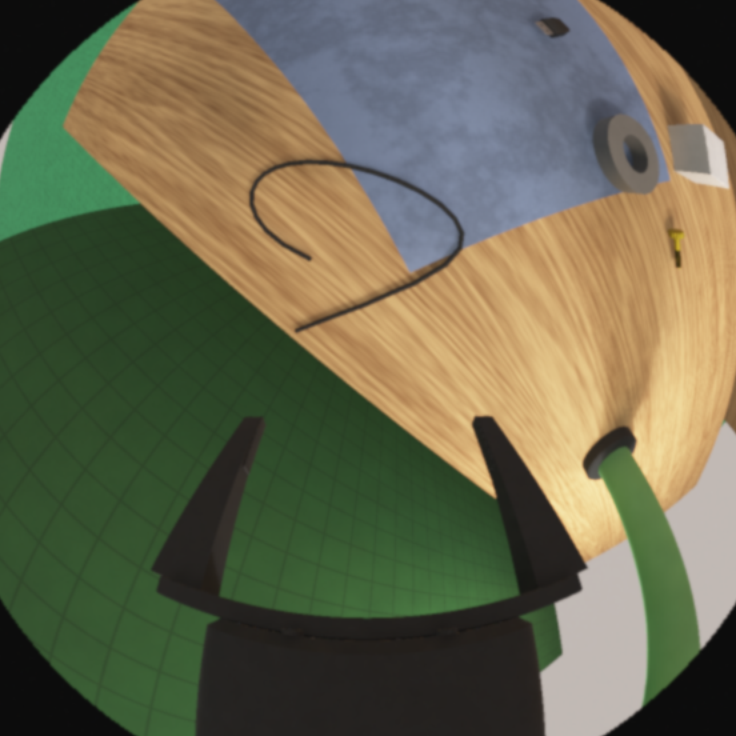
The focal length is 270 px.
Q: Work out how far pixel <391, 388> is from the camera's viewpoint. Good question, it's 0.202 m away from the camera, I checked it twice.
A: The stated value is 0.202 m.
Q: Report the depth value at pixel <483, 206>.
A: The depth is 0.129 m.
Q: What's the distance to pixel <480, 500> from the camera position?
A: 0.593 m.
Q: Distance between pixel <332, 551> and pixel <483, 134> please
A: It comes to 0.381 m.
